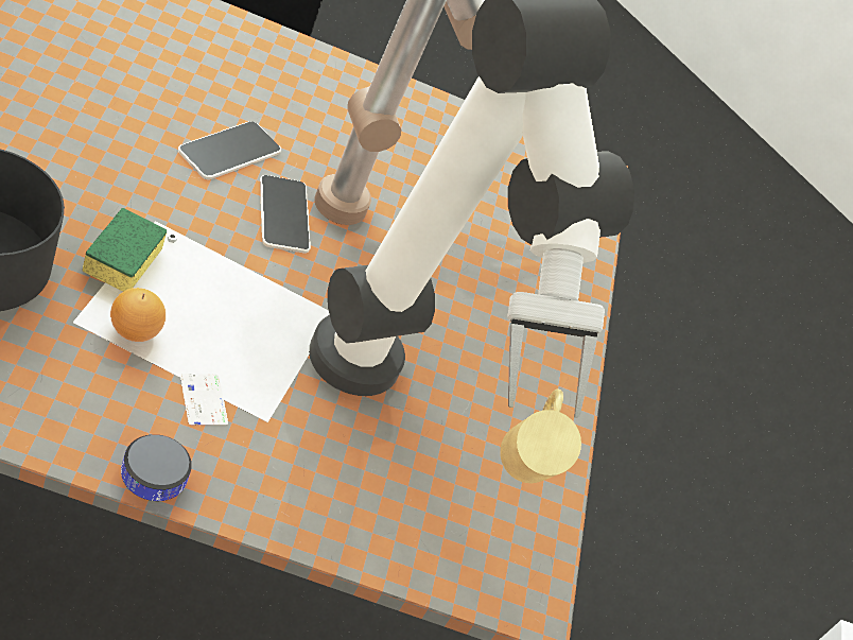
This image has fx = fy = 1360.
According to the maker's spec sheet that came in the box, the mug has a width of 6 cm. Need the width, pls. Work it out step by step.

Actual size = 6.0 cm, as given
No estimate is needed, so the answer is 6.0 cm.
